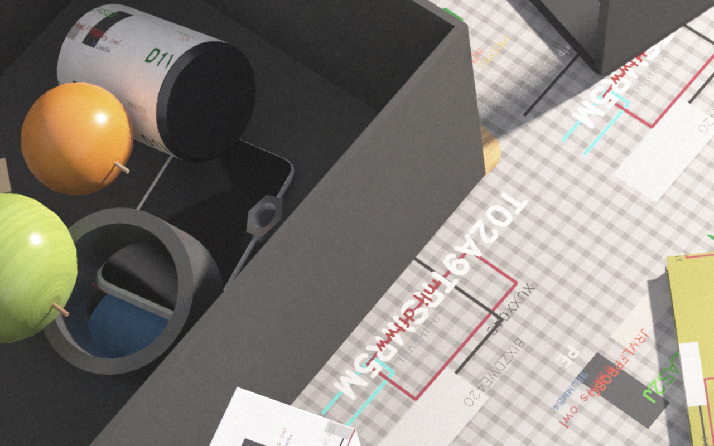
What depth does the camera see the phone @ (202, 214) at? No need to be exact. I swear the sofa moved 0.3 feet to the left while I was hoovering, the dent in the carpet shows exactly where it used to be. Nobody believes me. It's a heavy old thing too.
5 feet
